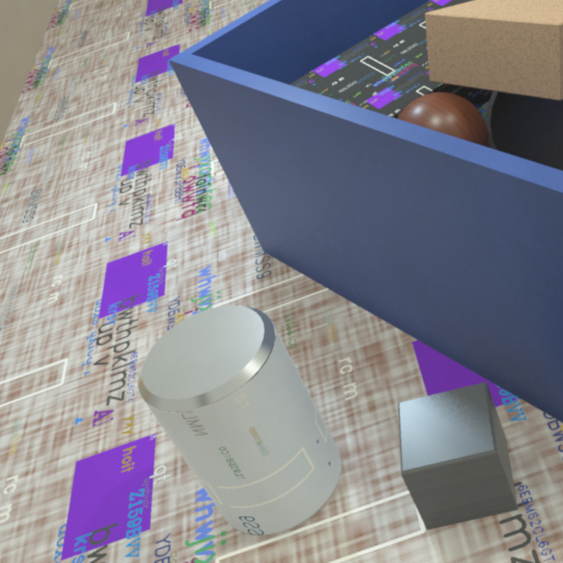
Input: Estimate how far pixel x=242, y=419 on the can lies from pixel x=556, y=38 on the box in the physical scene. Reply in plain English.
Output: The distance is about 10 inches.
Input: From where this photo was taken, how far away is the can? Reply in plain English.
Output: The camera is 17.5 inches from the can.
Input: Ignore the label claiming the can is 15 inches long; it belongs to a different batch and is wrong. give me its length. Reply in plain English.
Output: Looks like 4.9 inches.
